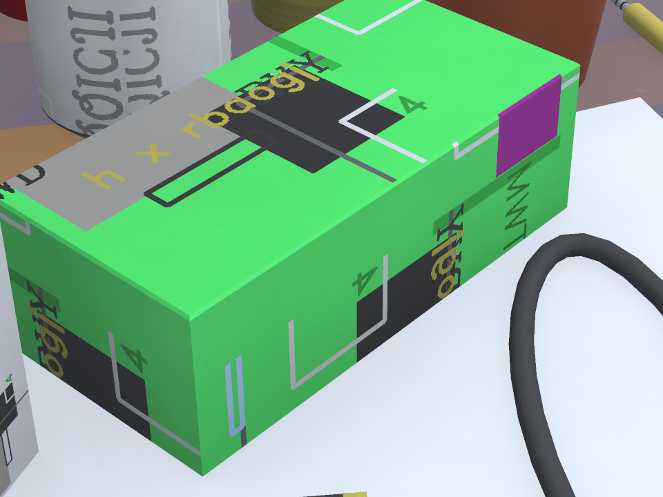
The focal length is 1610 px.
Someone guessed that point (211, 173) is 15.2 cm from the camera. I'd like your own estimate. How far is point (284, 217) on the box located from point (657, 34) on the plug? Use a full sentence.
Measured in 3D, the distance from point (284, 217) on the box to point (657, 34) on the plug is 22.2 cm.
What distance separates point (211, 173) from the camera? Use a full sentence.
The range from the camera to point (211, 173) is 41.9 cm.
